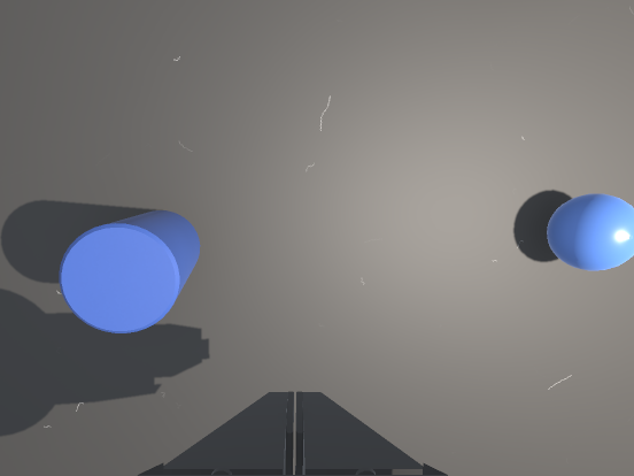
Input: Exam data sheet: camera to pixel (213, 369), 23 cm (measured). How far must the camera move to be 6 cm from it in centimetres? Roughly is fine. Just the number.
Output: 17
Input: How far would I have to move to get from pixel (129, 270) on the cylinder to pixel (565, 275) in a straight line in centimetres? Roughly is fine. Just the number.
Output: 28
